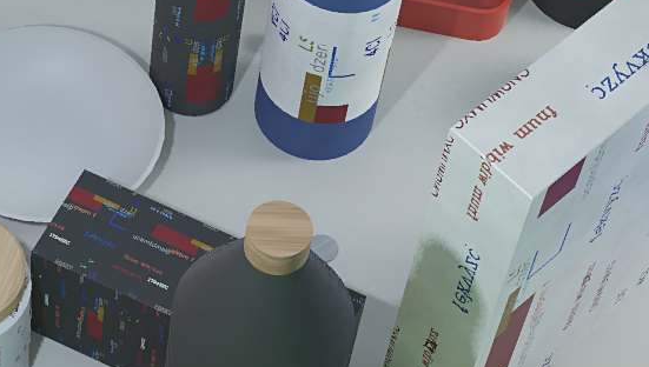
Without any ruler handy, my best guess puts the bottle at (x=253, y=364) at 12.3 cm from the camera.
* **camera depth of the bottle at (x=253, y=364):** 107.1 cm
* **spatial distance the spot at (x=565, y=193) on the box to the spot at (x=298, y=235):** 16.4 cm
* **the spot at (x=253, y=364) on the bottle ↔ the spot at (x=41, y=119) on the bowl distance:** 40.4 cm
